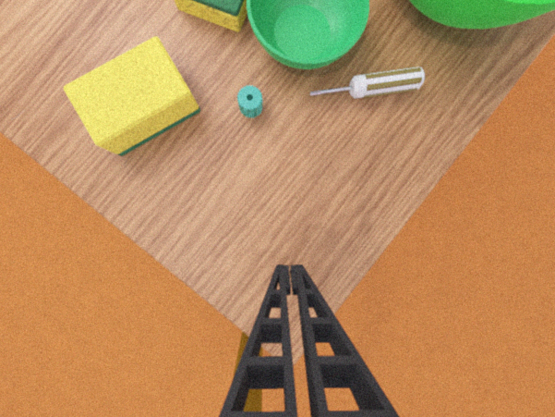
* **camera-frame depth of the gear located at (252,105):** 216 mm
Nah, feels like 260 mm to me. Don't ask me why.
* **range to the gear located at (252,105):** 216 mm
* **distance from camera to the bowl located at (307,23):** 237 mm
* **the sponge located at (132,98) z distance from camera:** 194 mm
